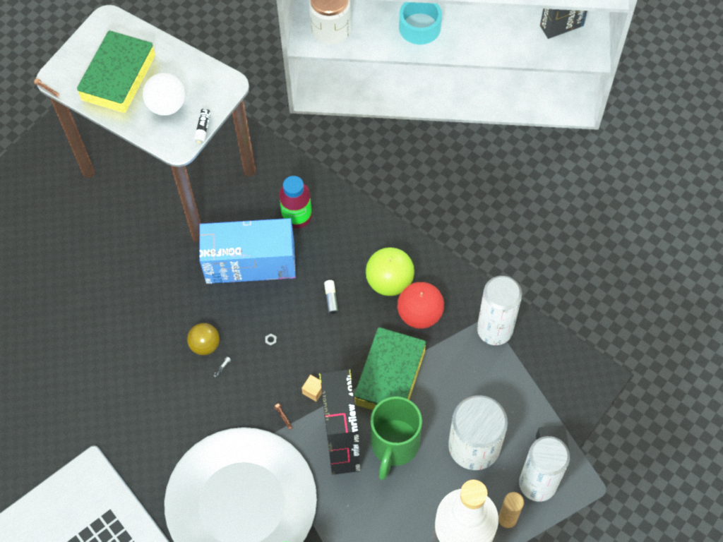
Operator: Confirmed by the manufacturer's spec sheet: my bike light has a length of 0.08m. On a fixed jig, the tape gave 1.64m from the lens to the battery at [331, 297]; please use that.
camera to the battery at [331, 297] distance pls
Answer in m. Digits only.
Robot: 1.64
